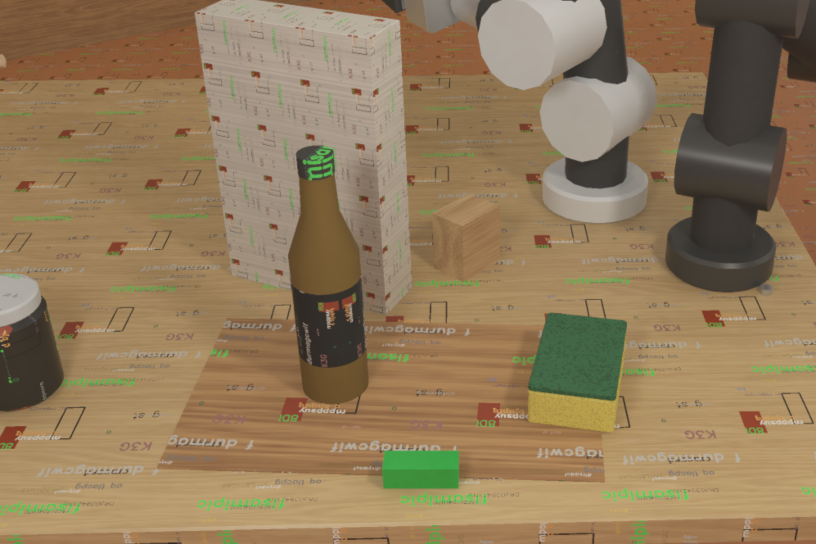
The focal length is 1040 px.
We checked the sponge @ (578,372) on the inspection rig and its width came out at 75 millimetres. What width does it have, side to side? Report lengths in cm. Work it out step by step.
Real size ≈ 7.5 cm (from the question)
There's nothing to calculate: the width is 7.5 cm.
